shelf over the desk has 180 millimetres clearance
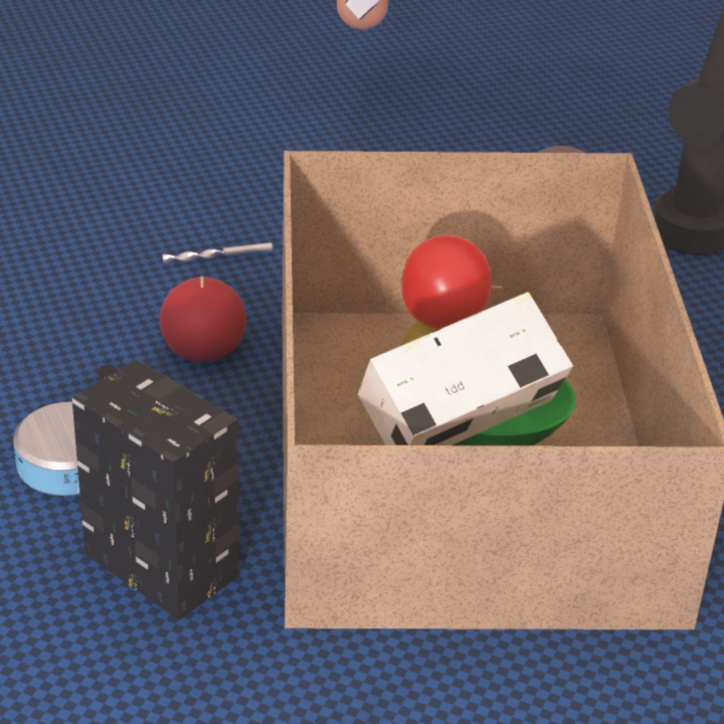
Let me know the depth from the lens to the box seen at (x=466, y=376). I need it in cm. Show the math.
Physical span ≈ 14.6 cm
Edge pixels: (371, 419), (556, 339)
Span in the image = √((556 - 371)² + (419 - 339)²) = 202 px
Focal length ≈ 1660 px
Distance from the camera = focal length × physical span / span in the image = 1660 × 14.6 / 202 = 120.0 cm
